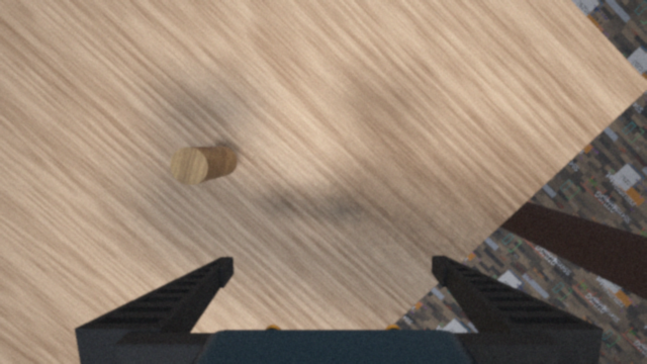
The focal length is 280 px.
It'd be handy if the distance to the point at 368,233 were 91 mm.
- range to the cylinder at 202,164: 205 mm
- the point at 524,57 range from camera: 245 mm
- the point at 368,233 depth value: 271 mm
